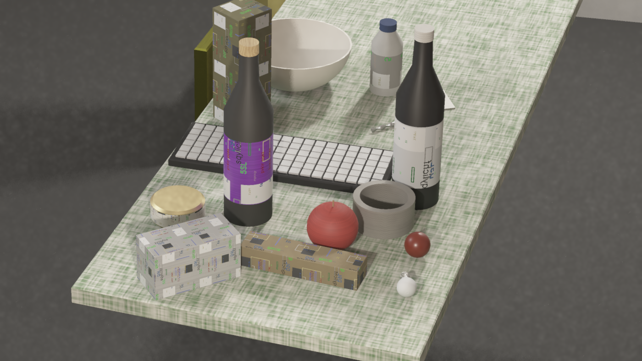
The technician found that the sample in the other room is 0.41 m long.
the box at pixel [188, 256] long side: 0.16 m.
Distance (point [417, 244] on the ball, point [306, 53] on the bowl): 0.66 m.
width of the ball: 0.04 m.
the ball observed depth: 2.91 m.
